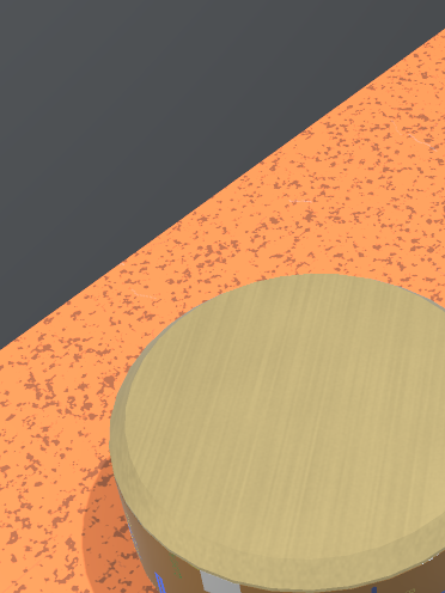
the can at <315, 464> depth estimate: 22.6 cm.
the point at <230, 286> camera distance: 31.6 cm.
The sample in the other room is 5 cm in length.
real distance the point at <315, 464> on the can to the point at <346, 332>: 3.6 cm.
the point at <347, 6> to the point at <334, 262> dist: 51.8 cm.
